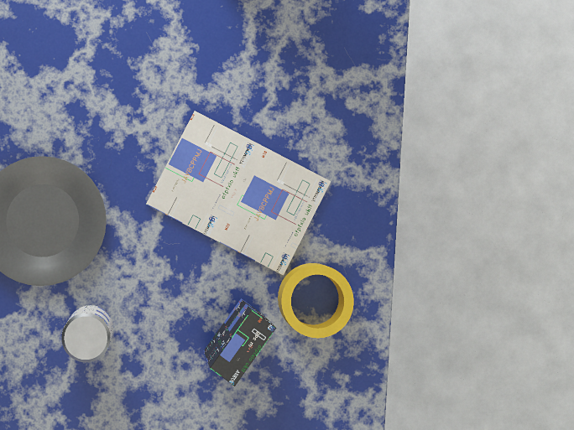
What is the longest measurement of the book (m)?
Probably 0.2 m.
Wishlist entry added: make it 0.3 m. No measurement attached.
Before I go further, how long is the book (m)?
Looks like 0.2 m.
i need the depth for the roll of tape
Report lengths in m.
It's roughly 1.7 m from the lens.
